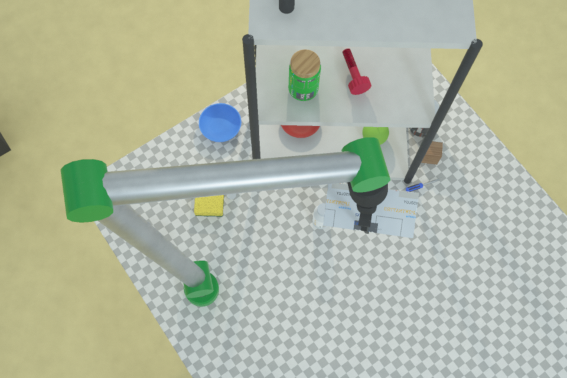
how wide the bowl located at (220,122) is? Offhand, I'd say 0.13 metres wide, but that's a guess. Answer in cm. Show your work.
Depth ≈ 181.0 cm
Edges: (198, 122), (241, 122)
Apparent size = 241 - 198 = 43 px
Focal length ≈ 670 px
Physical size = depth × apparent size / focal length = 181.0 × 43 / 670 = 11.6 cm
